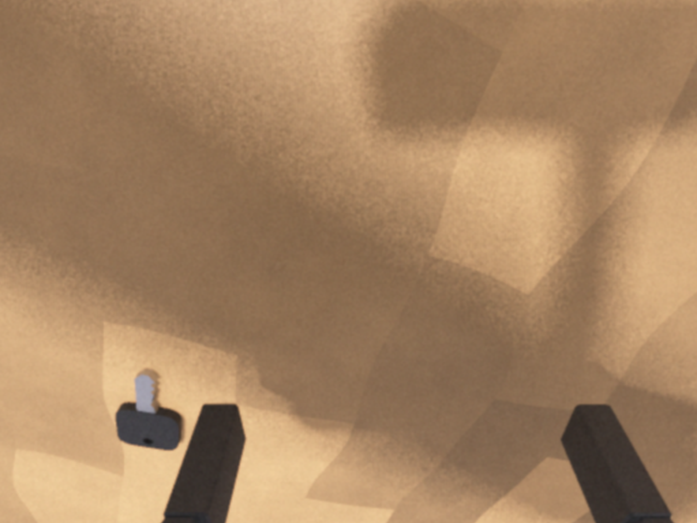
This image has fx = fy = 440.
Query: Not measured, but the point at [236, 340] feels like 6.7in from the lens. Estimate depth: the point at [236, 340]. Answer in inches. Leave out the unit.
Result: 5.6
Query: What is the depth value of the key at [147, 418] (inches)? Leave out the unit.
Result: 6.4
